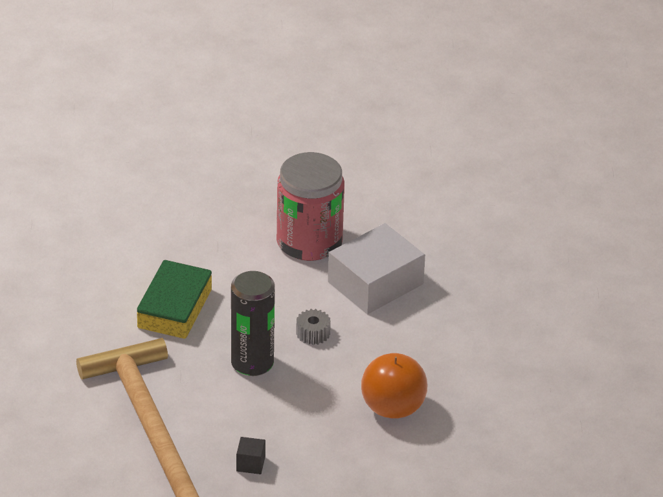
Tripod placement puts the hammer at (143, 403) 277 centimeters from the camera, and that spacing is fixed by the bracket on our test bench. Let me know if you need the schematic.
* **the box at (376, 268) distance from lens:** 290 centimeters
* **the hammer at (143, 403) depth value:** 277 centimeters
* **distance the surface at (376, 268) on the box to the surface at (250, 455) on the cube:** 29 centimeters
